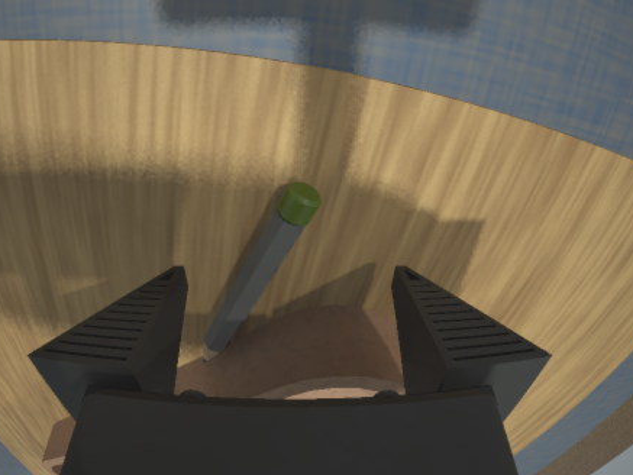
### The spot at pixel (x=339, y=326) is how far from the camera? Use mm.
132

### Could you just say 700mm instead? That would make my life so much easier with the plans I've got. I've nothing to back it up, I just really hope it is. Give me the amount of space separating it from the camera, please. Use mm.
132

